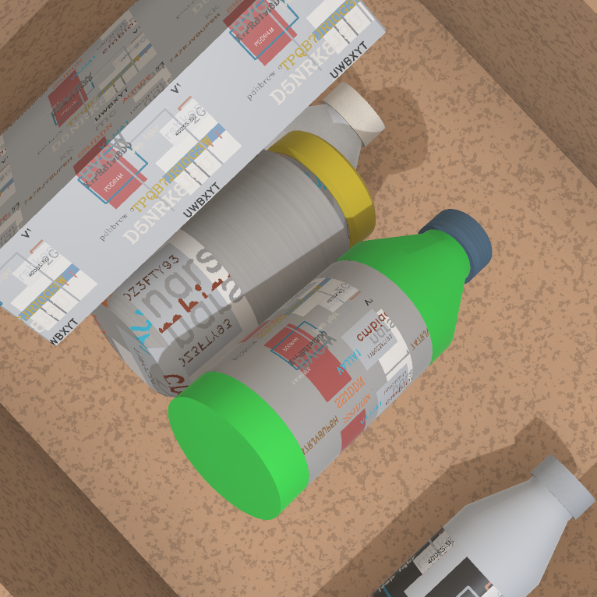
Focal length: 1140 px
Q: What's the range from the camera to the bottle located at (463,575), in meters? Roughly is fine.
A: 0.52 meters
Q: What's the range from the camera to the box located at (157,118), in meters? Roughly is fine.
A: 0.4 meters
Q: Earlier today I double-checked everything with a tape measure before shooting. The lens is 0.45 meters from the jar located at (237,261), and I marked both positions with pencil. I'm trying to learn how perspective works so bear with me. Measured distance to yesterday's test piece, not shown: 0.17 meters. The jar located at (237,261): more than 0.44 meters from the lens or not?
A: yes
